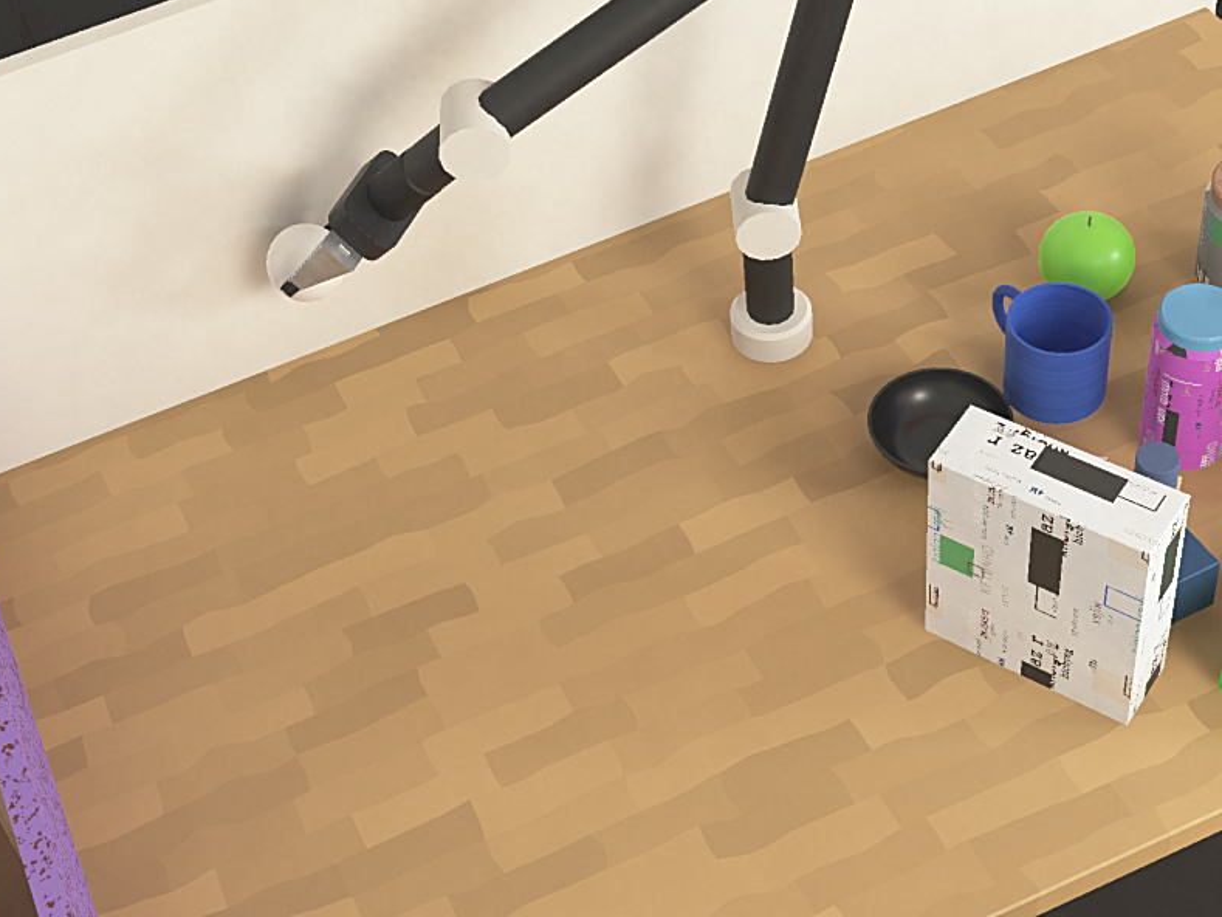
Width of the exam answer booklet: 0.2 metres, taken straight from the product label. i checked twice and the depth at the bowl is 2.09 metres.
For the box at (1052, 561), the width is 0.21 metres.
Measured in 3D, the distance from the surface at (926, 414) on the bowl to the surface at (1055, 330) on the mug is 0.15 metres.
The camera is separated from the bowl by 2.09 metres.
